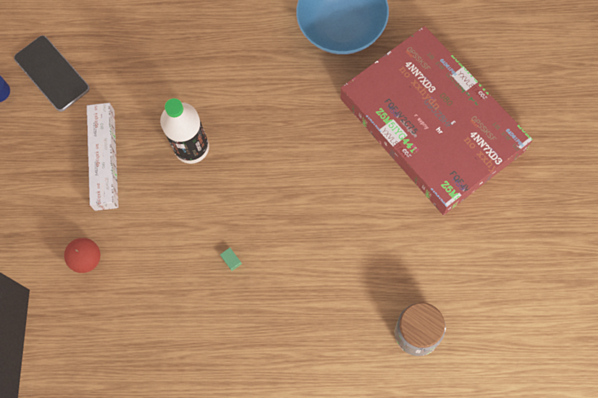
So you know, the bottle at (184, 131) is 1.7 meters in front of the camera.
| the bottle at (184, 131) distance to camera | 1.7 meters |
